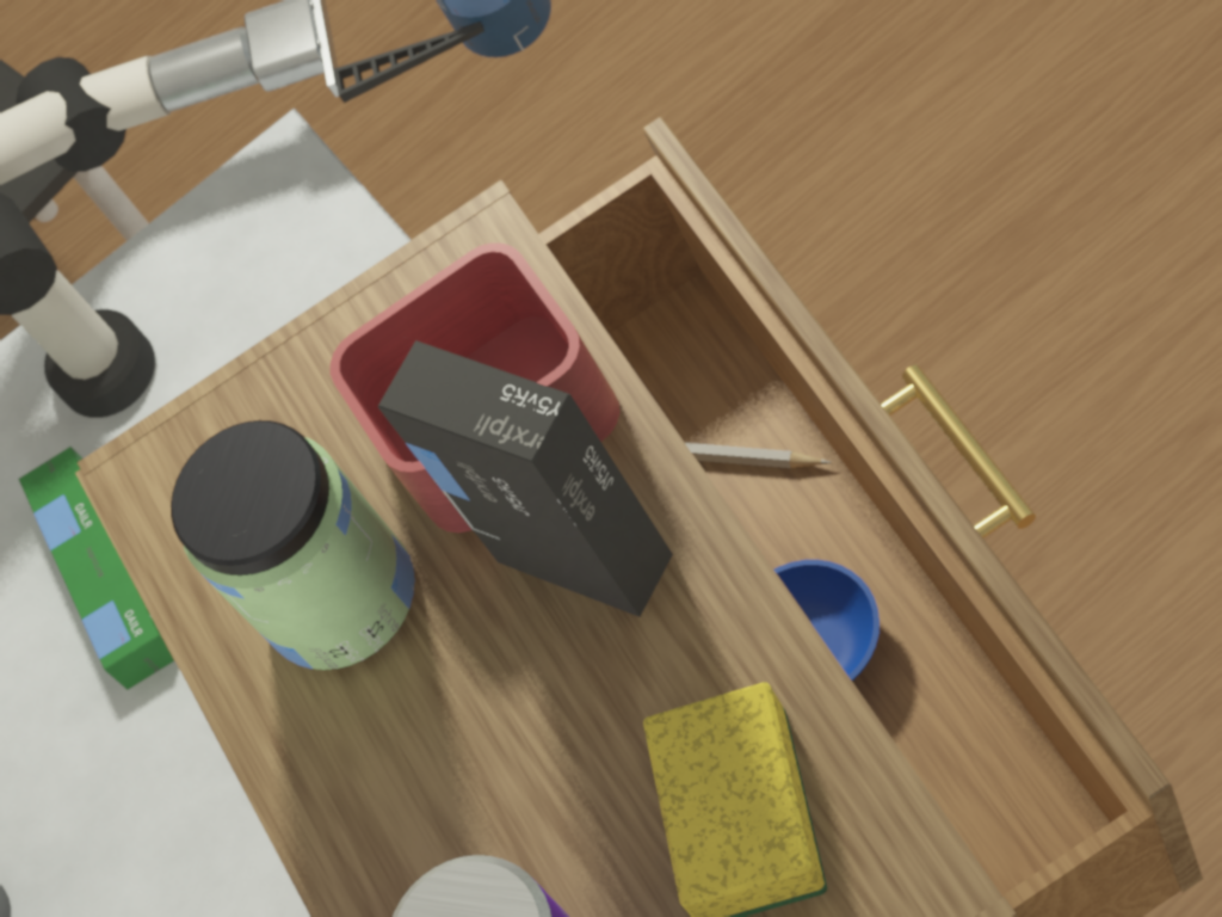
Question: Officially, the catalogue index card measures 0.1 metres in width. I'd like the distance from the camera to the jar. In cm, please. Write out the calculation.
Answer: Real span ≈ 8.0 cm
Opposite edges: (232, 605), (353, 484)
Span in the image = √((353 - 232)² + (605 - 484)²) = 171 px
Focal length ≈ 2780 px
Depth = focal length × real span / span in the image = 2780 × 8.0 / 171 = 130.1 cm
